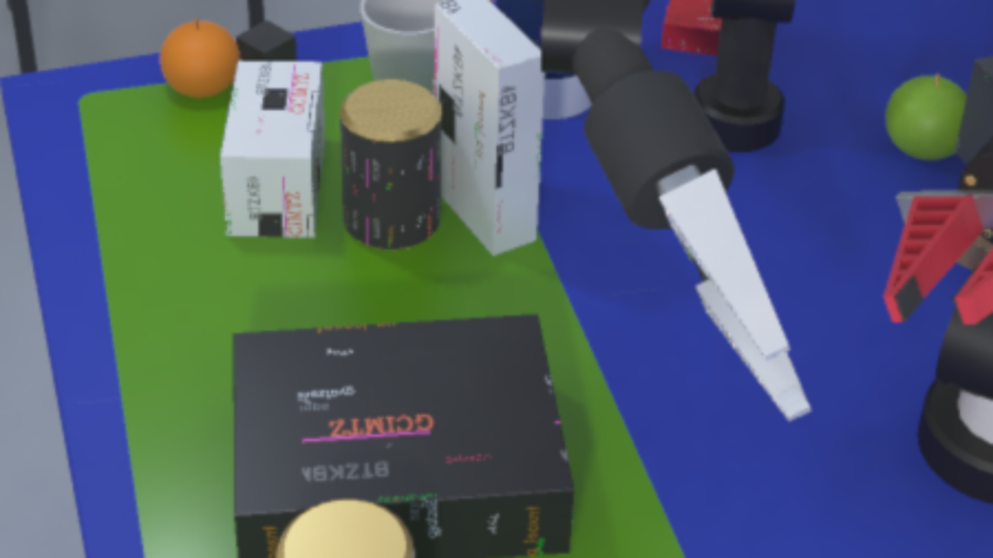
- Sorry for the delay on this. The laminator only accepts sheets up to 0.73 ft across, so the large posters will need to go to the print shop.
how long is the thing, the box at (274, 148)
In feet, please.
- approximately 0.5 ft
